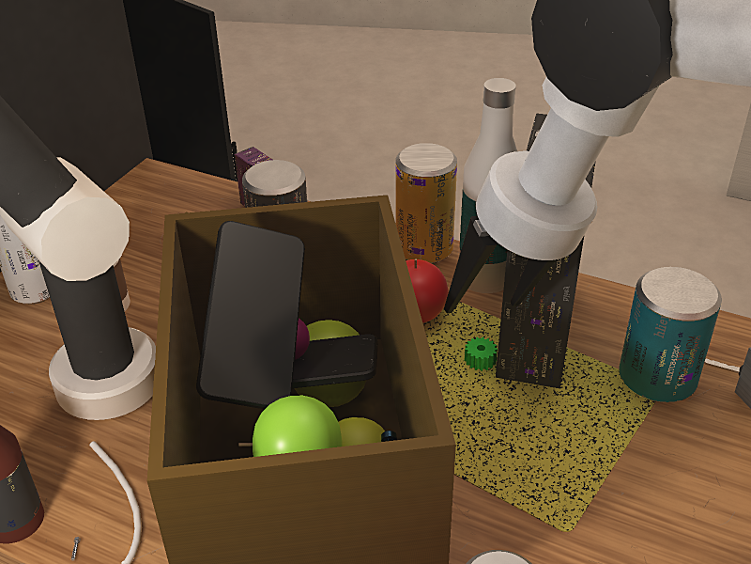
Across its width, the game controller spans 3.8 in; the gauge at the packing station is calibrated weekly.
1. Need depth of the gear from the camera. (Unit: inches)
35.2 in
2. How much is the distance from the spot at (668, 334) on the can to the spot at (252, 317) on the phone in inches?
14.3 in
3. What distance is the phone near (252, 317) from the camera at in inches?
29.1 in
